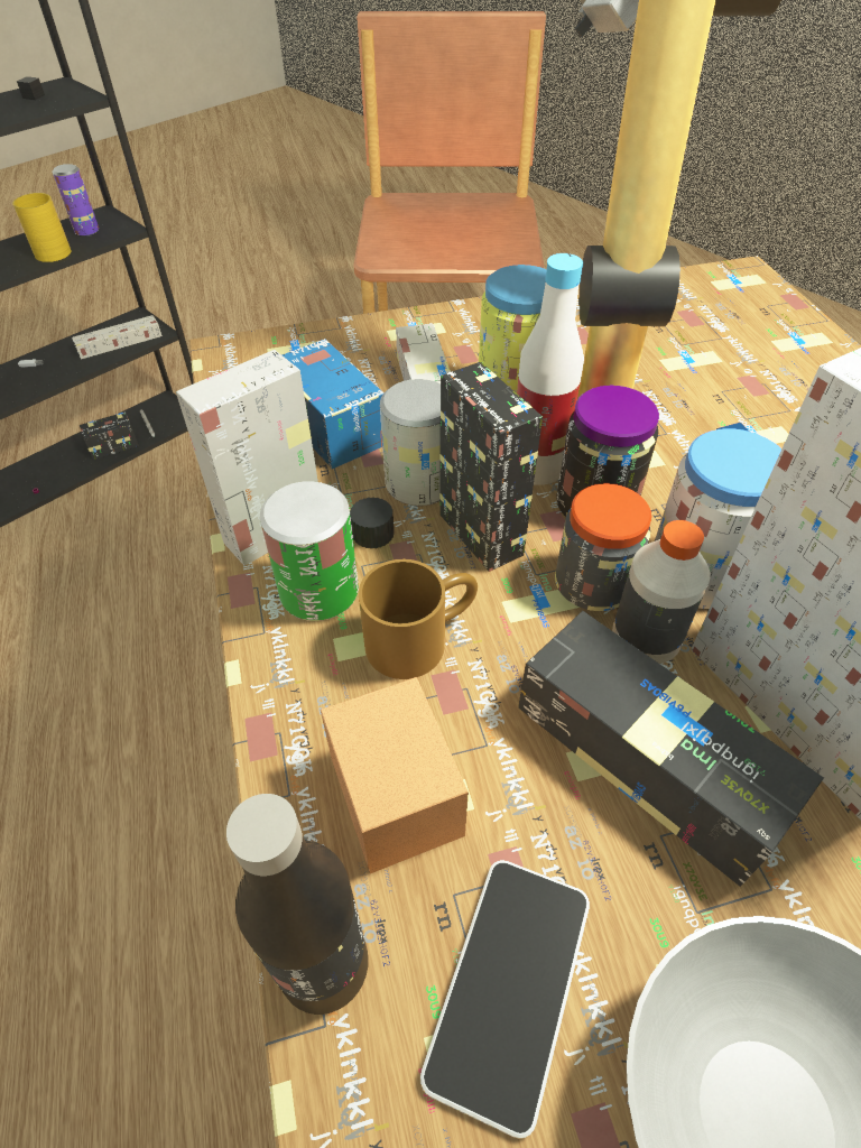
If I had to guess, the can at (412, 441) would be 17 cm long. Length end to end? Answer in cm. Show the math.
Distance ≈ 74.7 cm
Edges: (410, 380), (410, 505)
Span in pixels = 505 − 380 = 125 px
Focal length ≈ 750 px
True span = distance × span in pixels / focal length = 74.7 × 125 / 750 = 12.4 cm
